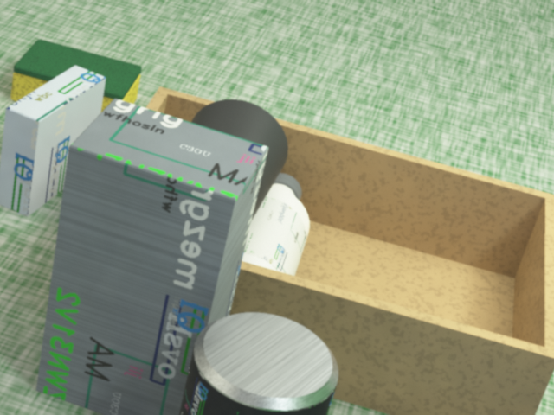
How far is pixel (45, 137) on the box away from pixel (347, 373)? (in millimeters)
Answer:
266 millimetres
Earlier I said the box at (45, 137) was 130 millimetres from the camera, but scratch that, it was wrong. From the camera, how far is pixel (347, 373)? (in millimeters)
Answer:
761 millimetres
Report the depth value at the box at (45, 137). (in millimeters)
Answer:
847 millimetres
